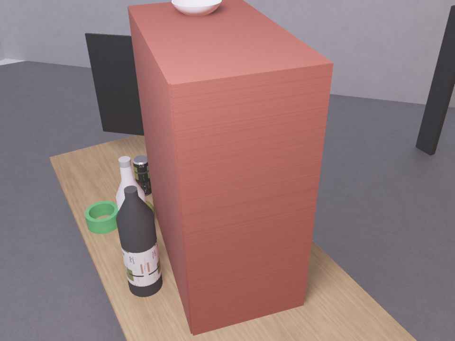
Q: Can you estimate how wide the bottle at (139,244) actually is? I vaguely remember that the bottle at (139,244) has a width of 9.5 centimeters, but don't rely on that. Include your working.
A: Distance from the camera ≈ 108.4 cm
Edges: (120, 243), (156, 238)
Size in pixels = sqrt((156 - 120)^2 + (243 - 238)^2) = 36 px
Focal length ≈ 450 px
Physical size = distance from the camera * size in pixels / focal length = 108.4 * 36 / 450 = 8.7 cm
